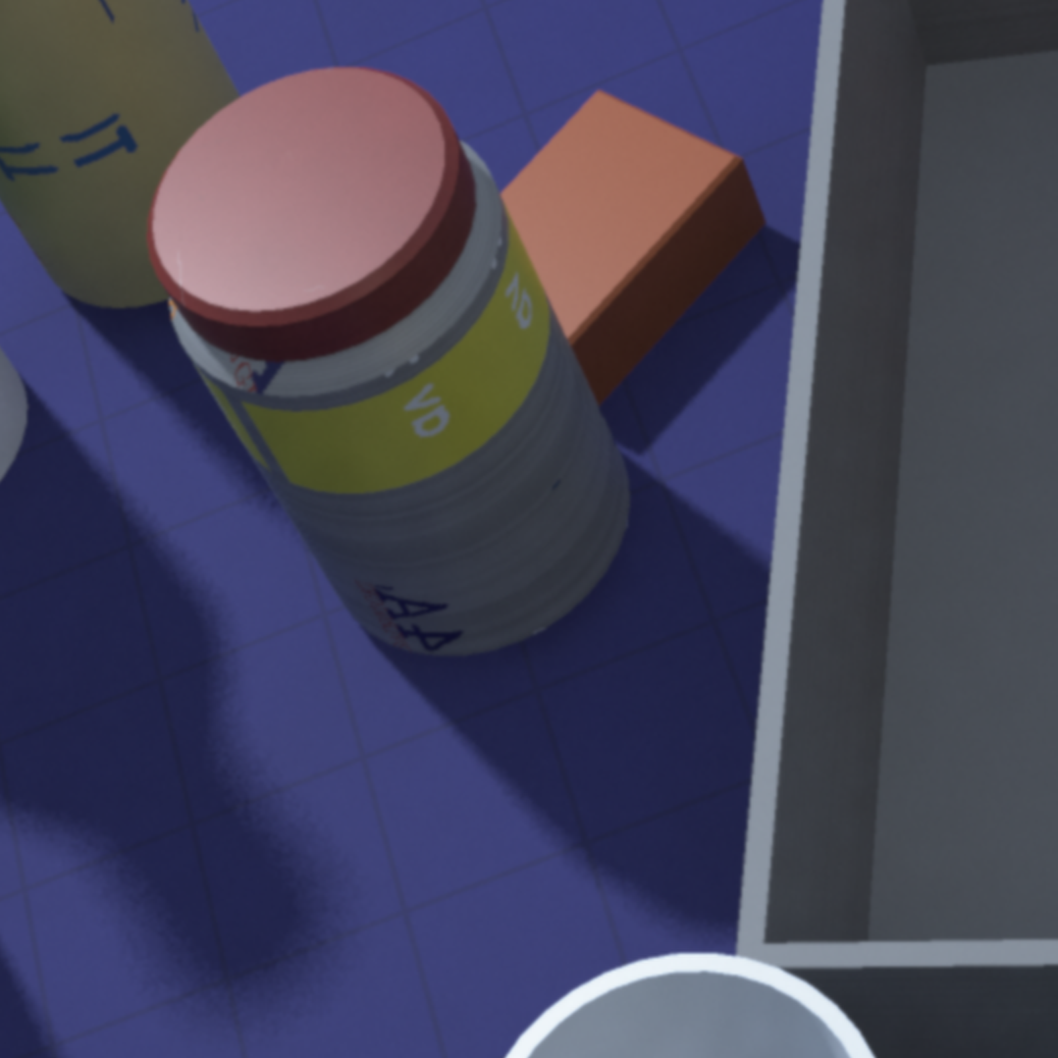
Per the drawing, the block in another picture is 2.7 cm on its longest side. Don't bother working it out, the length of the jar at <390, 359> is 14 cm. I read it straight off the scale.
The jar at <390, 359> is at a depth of 64.4 cm.
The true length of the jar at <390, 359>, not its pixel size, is 14 cm.
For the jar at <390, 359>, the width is 7.1 cm.
